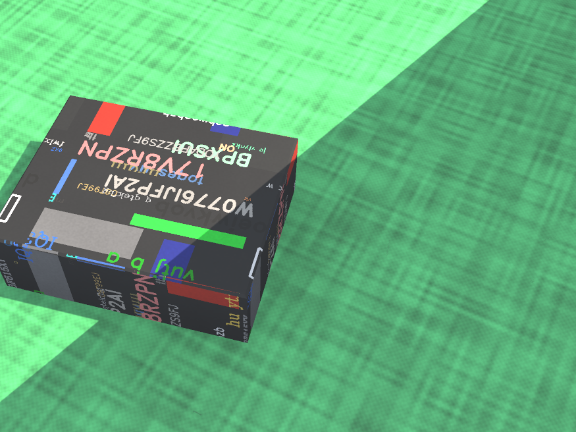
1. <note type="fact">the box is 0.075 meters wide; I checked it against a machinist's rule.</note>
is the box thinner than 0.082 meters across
Yes
